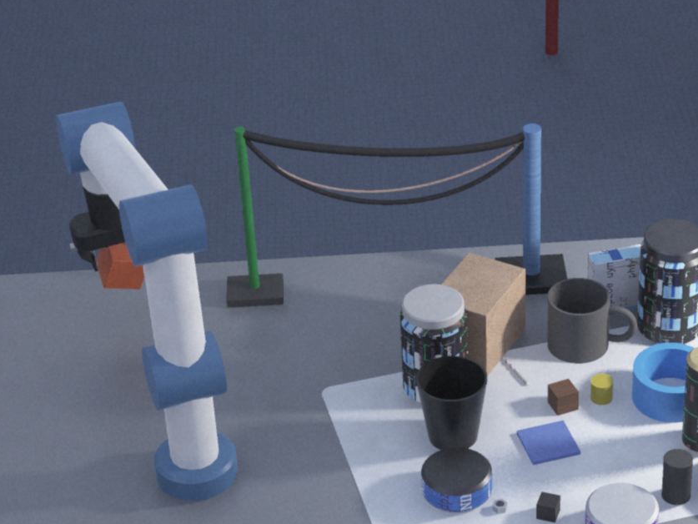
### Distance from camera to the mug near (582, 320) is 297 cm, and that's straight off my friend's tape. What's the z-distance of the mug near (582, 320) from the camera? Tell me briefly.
The z-distance from the camera to the mug near (582, 320) is 297 cm.

